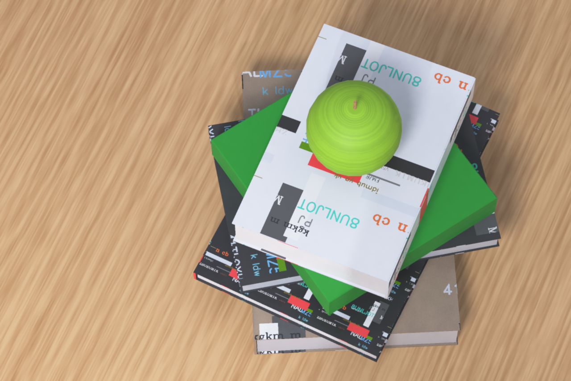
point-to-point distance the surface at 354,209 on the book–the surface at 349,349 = 14 centimeters.
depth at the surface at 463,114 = 172 centimeters.
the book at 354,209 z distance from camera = 167 centimeters.
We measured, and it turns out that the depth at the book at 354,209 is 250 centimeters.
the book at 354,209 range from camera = 250 centimeters.
